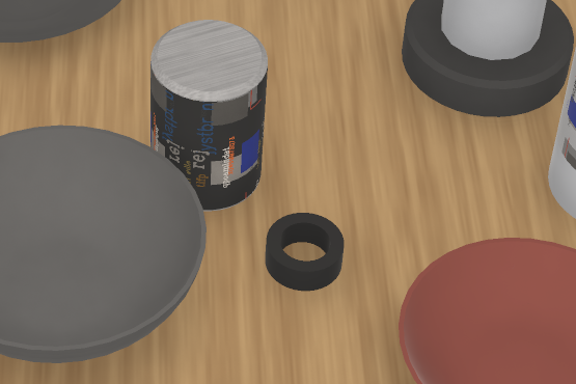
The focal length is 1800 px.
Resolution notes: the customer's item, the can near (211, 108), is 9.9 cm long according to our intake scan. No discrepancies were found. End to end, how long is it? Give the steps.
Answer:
Physical size ≈ 9.9 cm, as given
There's nothing to calculate: the length is 9.9 cm.
